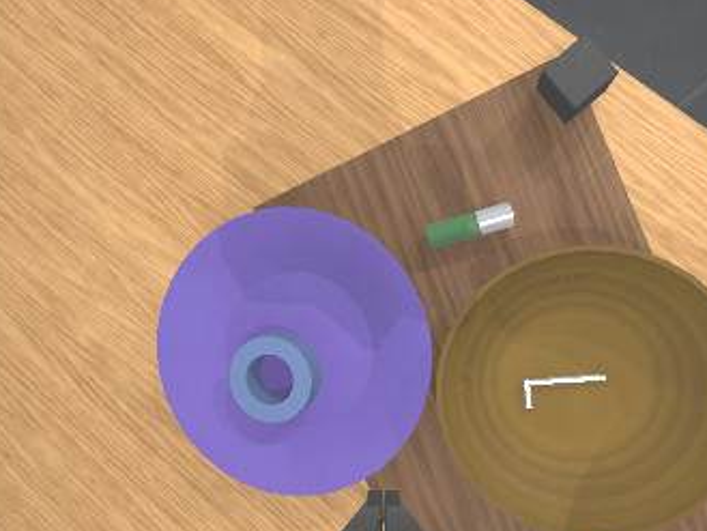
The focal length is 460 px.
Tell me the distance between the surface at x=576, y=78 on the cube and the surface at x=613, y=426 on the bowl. About 19.3cm
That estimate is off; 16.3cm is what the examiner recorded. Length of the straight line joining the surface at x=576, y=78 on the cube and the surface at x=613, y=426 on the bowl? 16.3cm
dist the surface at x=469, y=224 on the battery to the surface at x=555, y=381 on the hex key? About 8.8cm
